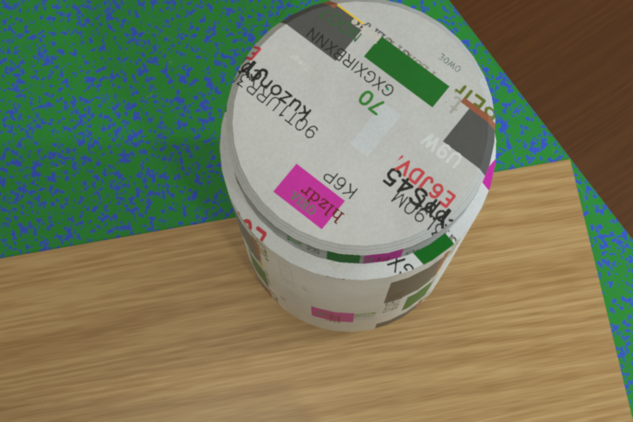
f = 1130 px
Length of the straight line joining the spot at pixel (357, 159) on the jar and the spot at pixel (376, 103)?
About 1.5 cm.
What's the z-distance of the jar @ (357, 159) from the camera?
It's about 27.8 cm away.
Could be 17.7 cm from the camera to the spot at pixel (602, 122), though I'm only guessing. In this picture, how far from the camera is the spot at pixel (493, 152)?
Maybe 29.8 cm.
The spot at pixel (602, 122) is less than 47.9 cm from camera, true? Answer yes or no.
No
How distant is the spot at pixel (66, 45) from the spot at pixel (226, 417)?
It's about 15.2 cm.
